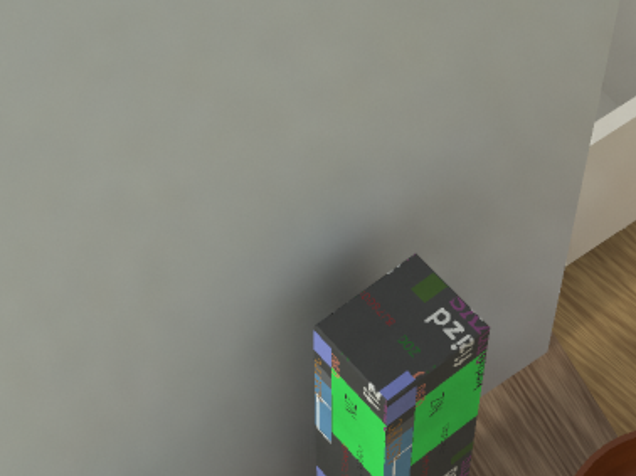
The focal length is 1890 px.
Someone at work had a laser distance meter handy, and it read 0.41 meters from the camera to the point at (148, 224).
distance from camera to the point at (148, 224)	0.41 meters.
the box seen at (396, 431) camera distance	0.47 meters.
